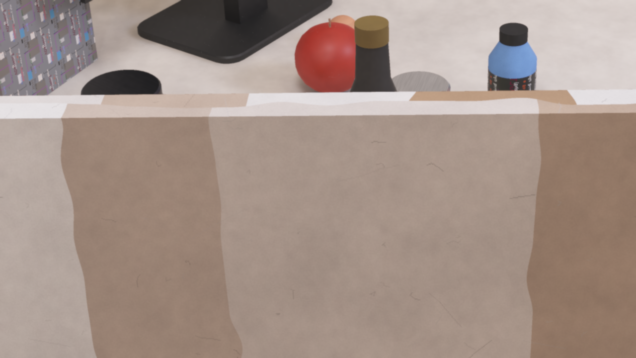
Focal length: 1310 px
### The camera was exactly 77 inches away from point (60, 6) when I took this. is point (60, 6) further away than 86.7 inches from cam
No

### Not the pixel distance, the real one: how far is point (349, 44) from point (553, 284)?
Straight line: 45.3 inches.

